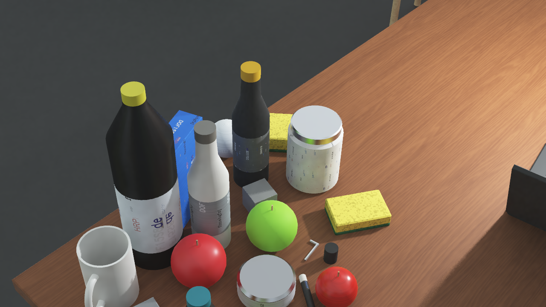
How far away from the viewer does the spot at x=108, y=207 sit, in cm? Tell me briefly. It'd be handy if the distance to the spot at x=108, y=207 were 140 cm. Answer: Relative to the camera, the spot at x=108, y=207 sits at a depth of 222.5 cm.
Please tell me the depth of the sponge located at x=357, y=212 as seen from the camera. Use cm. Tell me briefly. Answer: The depth of the sponge located at x=357, y=212 is 113.1 cm.
